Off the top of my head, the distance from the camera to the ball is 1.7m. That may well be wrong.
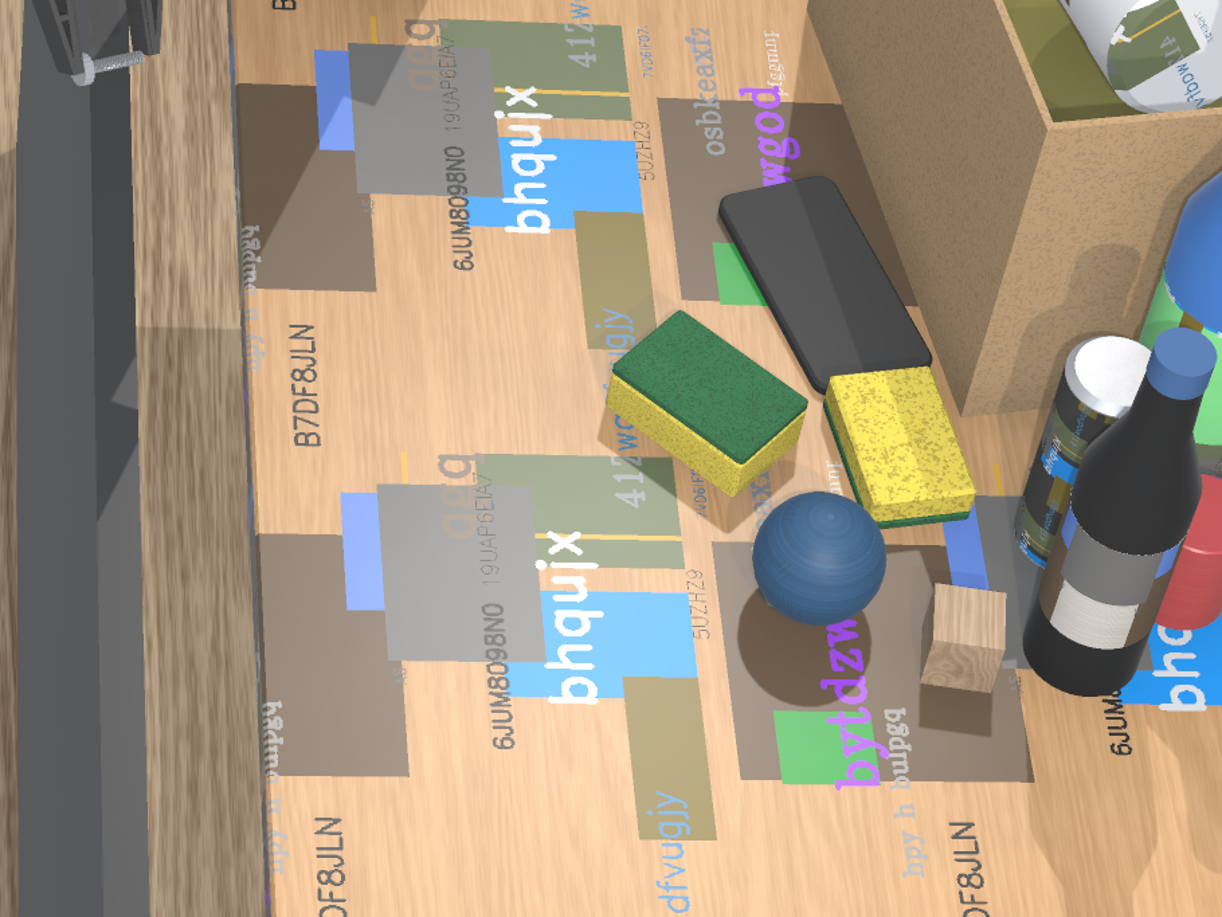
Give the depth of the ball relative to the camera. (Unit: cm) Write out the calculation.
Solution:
Real span: about 6.6 cm
Endpoints: (752, 558), (885, 558)
Apparent span = 885 - 752 = 133 px
Focal length: about 4640 px
Depth = focal length * real span / apparent span = 4640 * 6.6 / 133 = 230.3 cm
